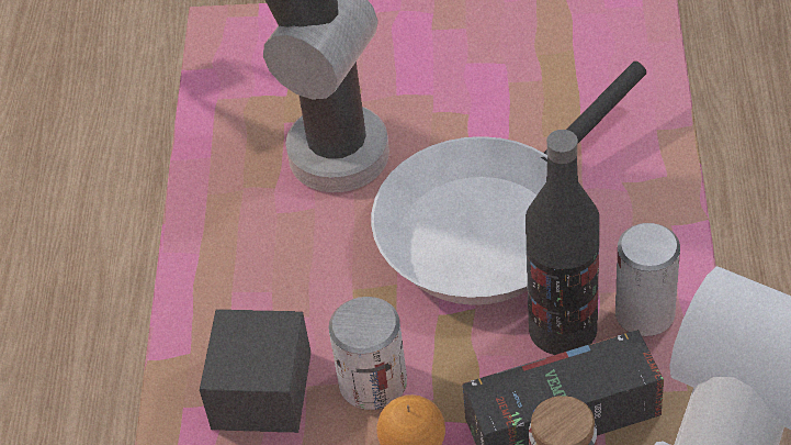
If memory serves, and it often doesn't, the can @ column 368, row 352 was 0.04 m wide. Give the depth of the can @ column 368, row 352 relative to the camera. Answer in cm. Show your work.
Physical size ≈ 7.3 cm
Endpoints: (334, 358), (403, 348)
Apparent size = √((403 - 334)² + (358 - 348)²) = 70 px
Focal length ≈ 1690 px
Depth = focal length × physical size / apparent size = 1690 × 7.3 / 70 = 176.2 cm
